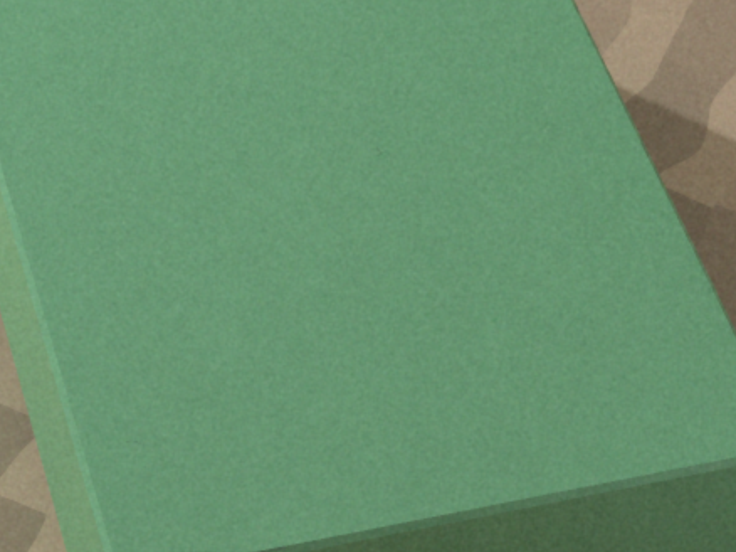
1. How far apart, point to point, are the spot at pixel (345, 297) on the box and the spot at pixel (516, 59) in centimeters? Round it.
About 5 centimetres apart.
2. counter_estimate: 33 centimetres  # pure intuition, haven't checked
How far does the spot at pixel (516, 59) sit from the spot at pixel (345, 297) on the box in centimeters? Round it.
Just about 5 centimetres.
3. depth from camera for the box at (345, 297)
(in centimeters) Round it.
Approximately 36 centimetres.
